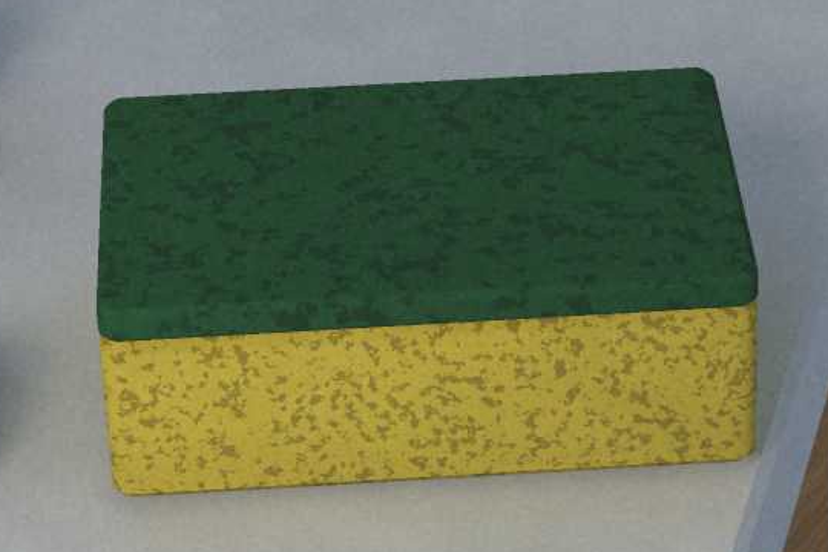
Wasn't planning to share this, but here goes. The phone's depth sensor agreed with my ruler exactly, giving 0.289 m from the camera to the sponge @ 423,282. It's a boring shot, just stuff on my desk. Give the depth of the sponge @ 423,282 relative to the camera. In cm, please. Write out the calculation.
Distance = 28.9 cm (from the question)
So the depth is 28.9 cm.
